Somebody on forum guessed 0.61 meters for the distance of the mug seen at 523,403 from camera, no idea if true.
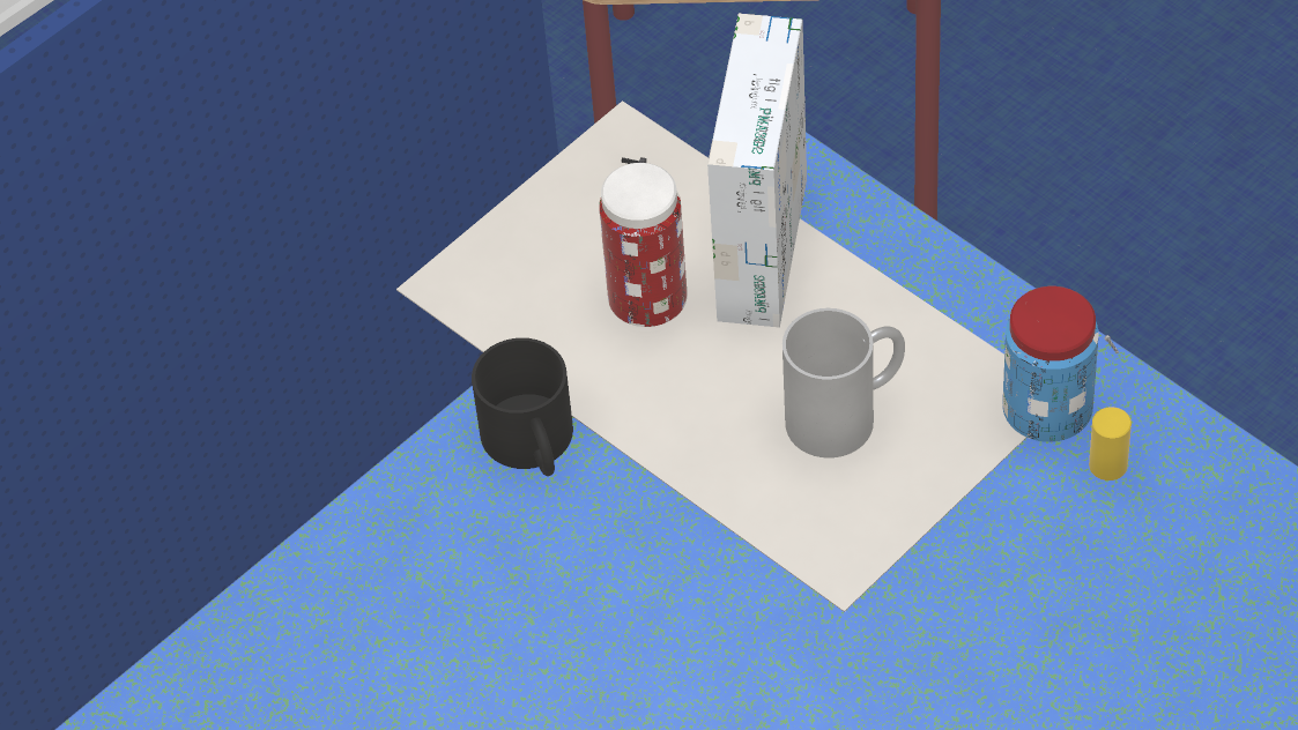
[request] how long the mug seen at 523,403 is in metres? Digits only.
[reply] 0.11
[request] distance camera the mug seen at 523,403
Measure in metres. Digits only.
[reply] 3.13
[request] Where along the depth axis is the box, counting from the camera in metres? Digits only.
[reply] 3.01
